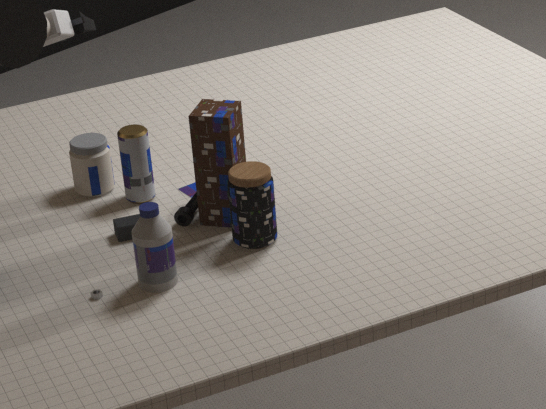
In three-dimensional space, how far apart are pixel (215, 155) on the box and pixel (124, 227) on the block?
about 0.2 m
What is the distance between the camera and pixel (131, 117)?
about 2.61 m
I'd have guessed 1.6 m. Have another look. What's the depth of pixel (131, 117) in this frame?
about 2.61 m
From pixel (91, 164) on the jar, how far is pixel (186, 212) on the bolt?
about 0.22 m
